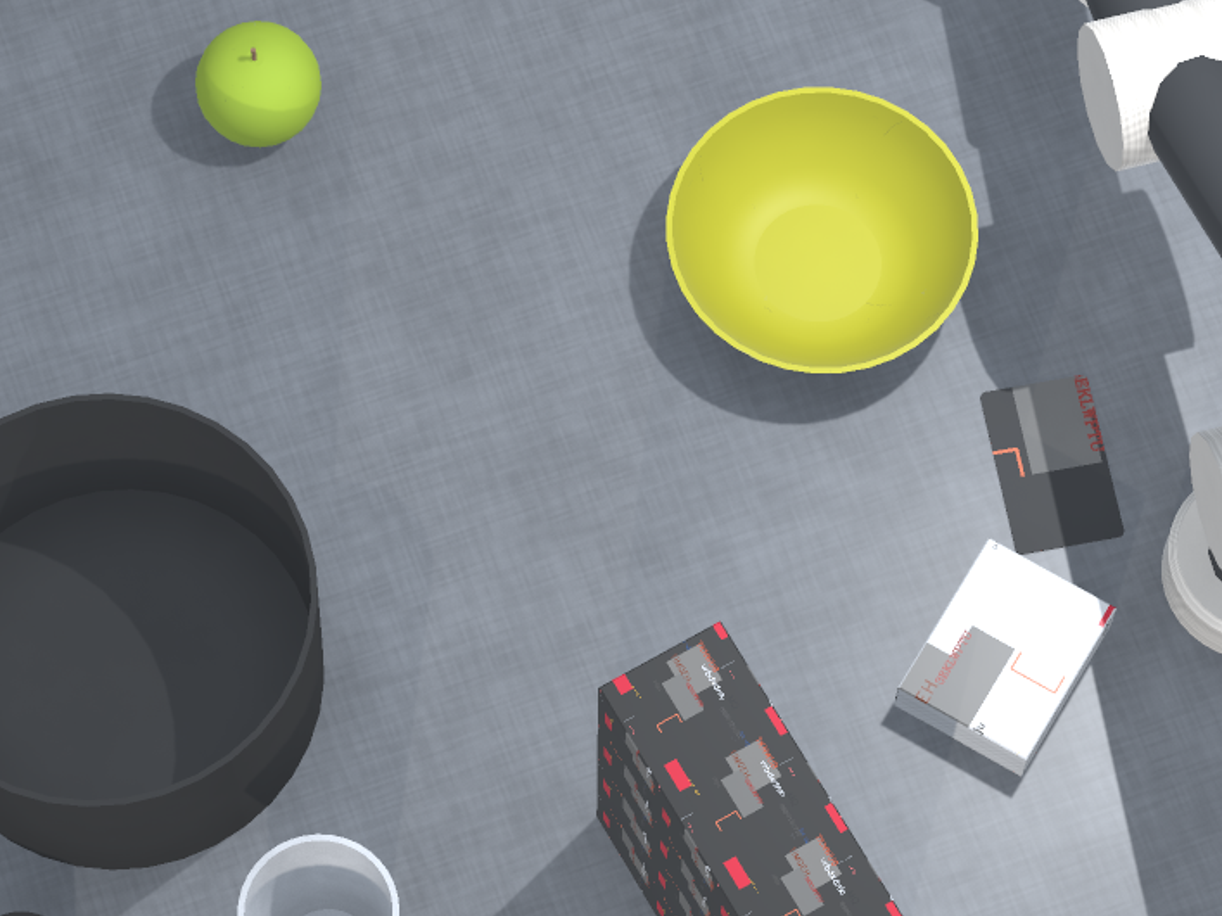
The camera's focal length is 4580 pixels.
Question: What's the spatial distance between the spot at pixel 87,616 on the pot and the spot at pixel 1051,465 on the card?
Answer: 0.47 m

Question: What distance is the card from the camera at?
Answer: 2.24 m

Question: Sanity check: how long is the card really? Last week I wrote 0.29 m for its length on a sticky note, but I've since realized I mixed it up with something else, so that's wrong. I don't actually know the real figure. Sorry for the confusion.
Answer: 0.08 m

